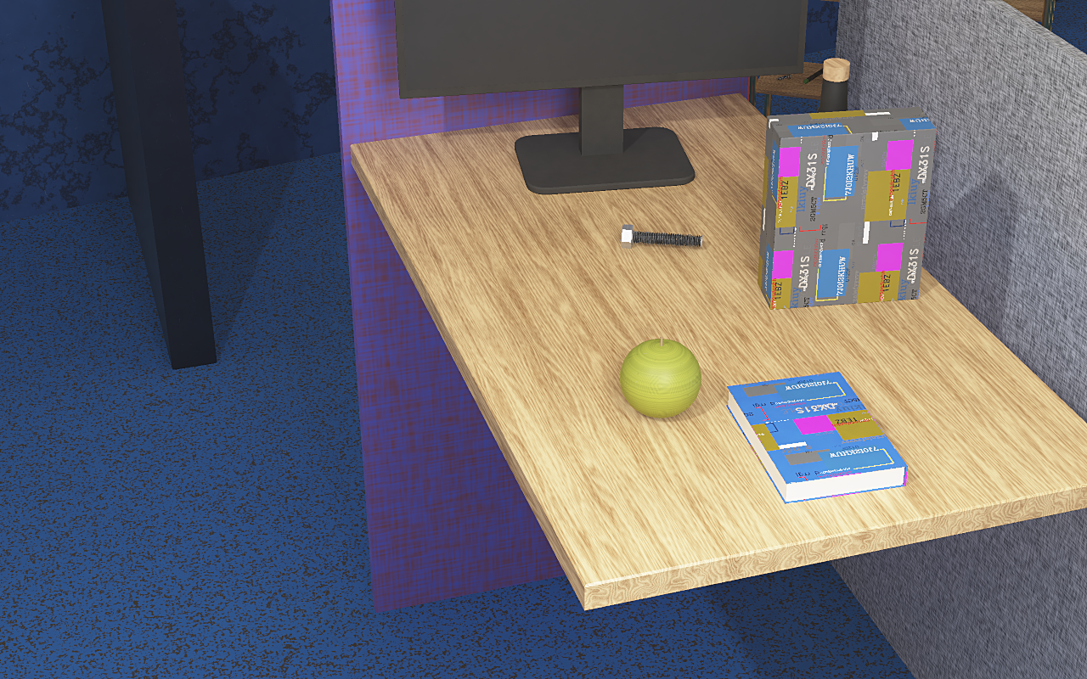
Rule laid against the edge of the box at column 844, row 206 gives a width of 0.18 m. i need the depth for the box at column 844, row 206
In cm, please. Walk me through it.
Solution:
True size = 18.0 cm (as stated)
Edge pixels: (762, 203), (926, 213)
Size in pixels = sqrt((926 - 762)^2 + (213 - 203)^2) = 164 px
Focal length ≈ 1810 px
Depth = focal length * true size / size in pixels = 1810 * 18.0 / 164 = 198.7 cm
